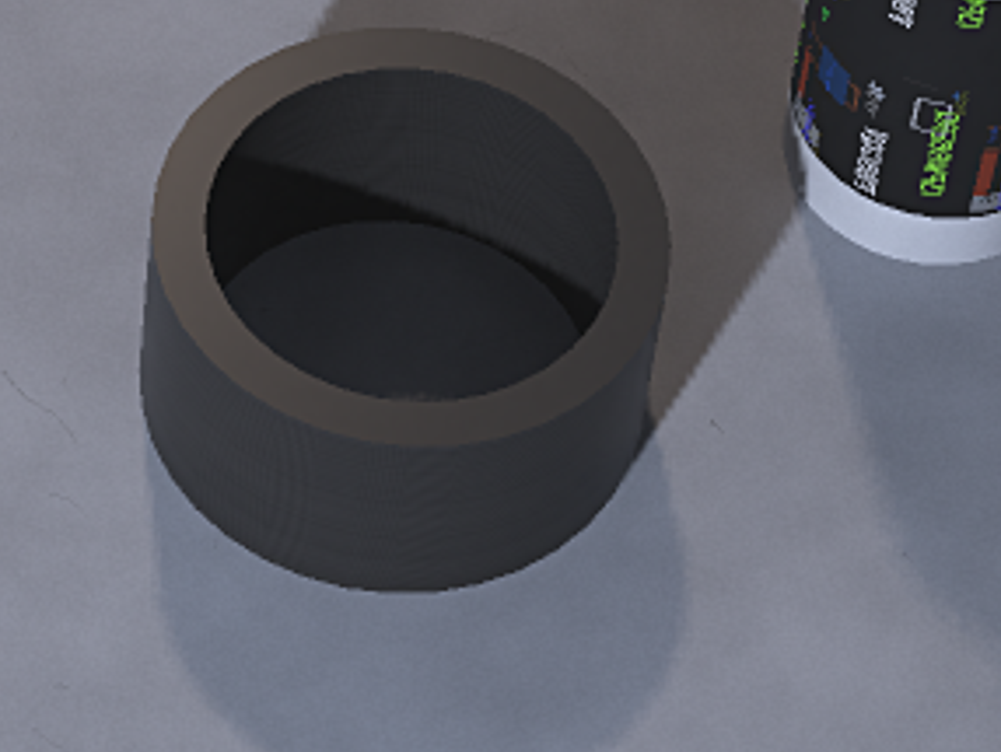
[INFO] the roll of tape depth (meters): 1.36
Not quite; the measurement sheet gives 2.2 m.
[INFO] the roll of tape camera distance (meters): 2.2
